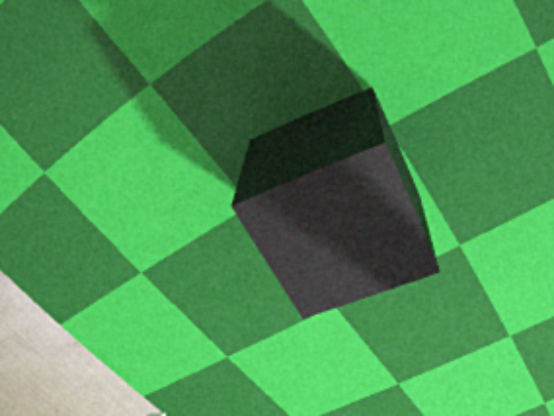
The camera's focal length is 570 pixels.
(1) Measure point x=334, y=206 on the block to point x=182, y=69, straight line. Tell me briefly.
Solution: Estimated: 4.6 cm.
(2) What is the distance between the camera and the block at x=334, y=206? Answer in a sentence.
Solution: Its depth is about 9.8 cm.
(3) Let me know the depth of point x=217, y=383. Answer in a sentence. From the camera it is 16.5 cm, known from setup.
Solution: I'll go with the given 16.5 cm.
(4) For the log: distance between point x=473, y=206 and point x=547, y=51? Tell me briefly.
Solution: 4 cm
